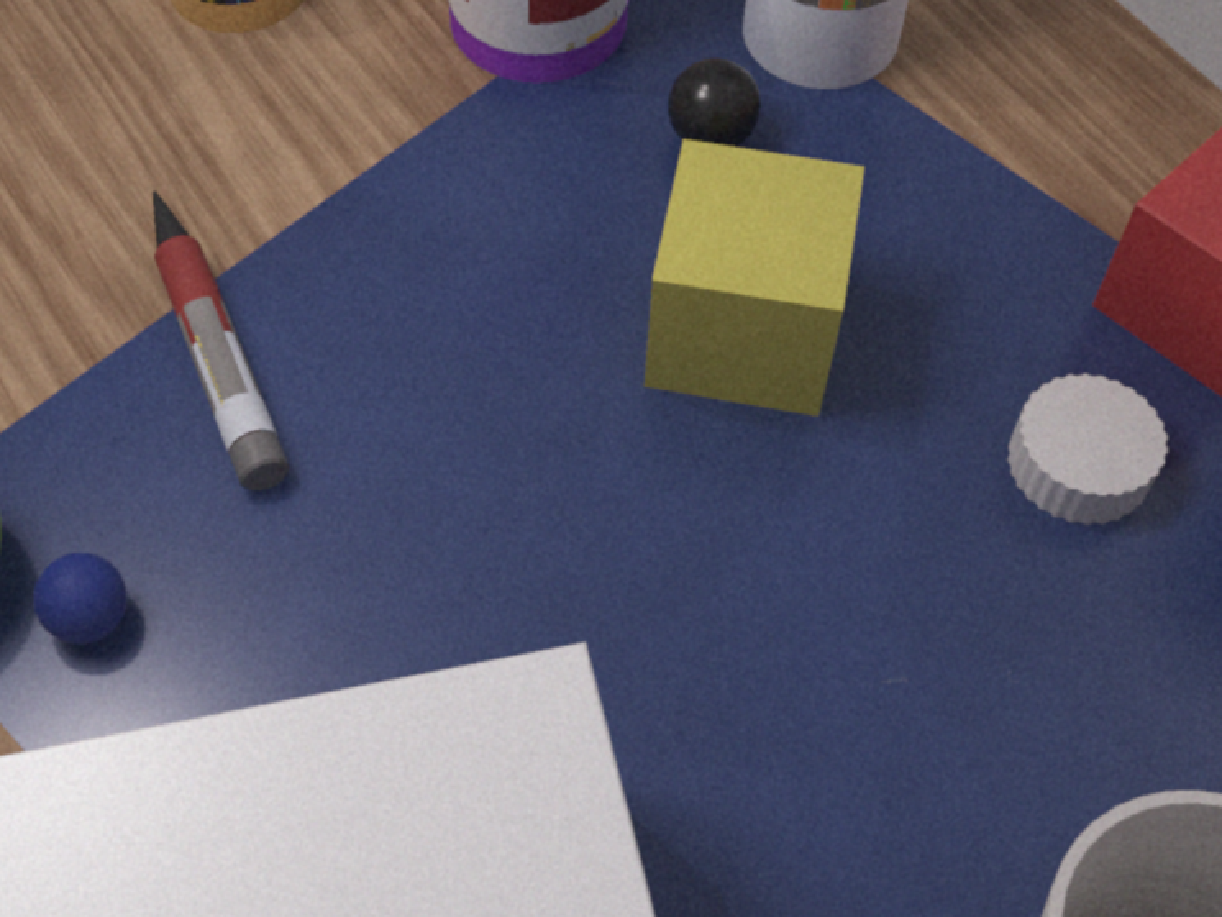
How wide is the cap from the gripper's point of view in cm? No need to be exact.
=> About 4 centimeters.
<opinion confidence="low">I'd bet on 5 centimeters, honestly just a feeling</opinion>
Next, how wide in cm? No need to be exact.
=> About 4 centimeters.
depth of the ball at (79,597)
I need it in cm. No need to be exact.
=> About 53 centimeters.
